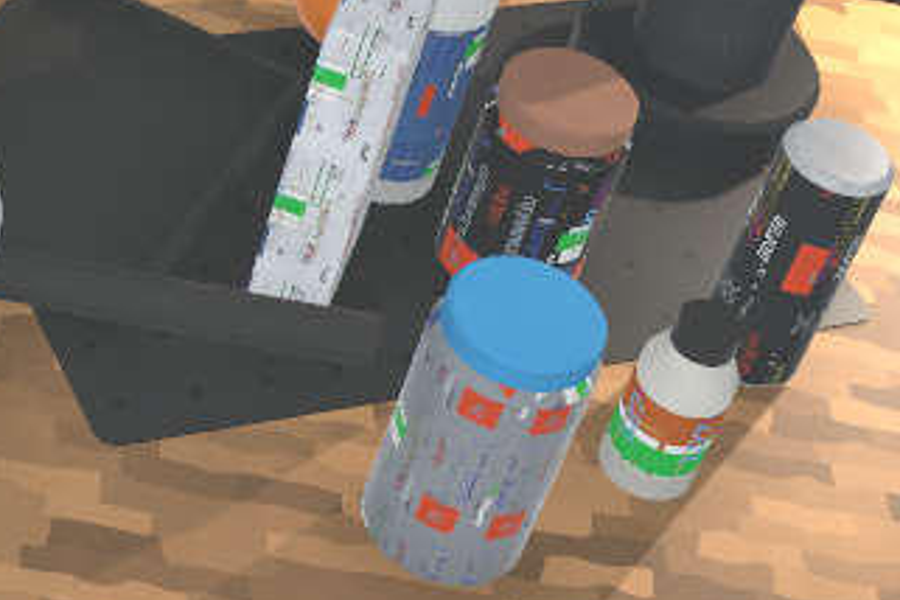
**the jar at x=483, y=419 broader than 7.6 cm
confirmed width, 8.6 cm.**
yes

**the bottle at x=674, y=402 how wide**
5.3 cm

